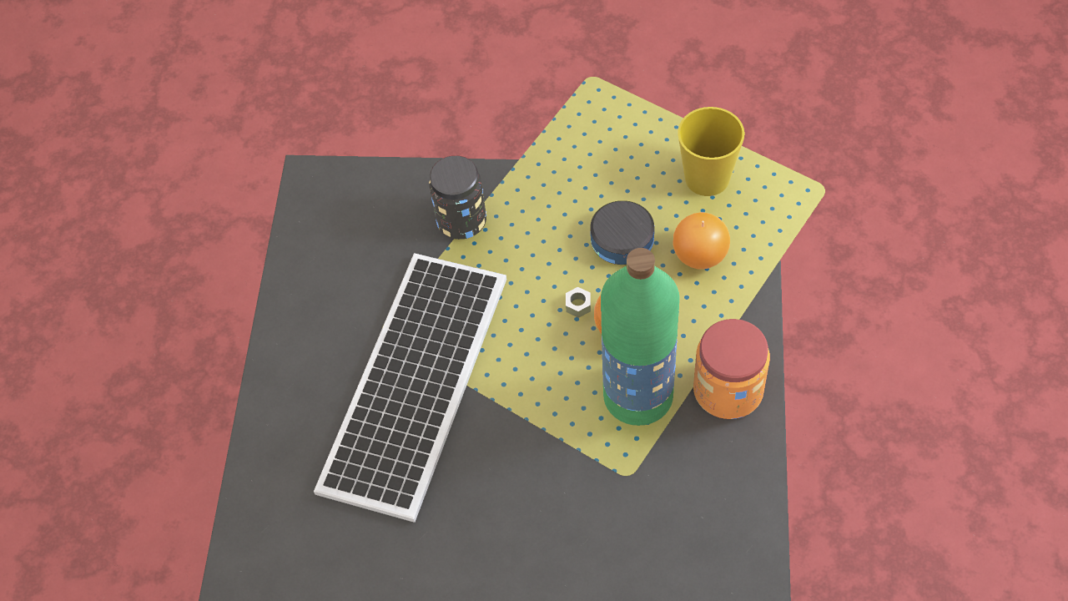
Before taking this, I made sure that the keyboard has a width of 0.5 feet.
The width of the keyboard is 0.5 feet.
